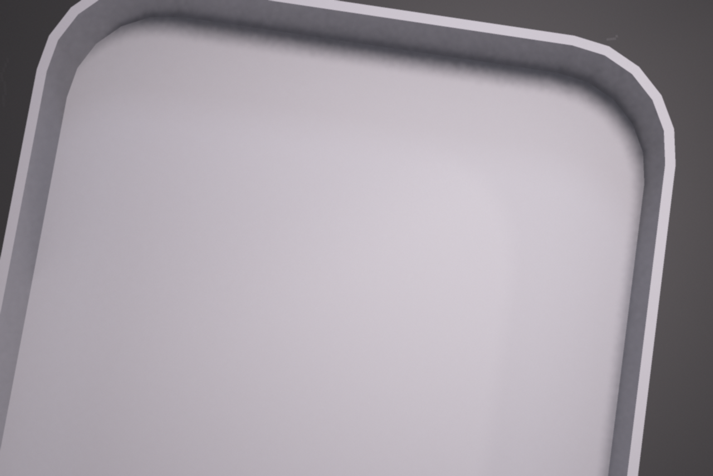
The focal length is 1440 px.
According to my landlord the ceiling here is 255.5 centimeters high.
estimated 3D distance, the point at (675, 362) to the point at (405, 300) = 8.8 centimeters
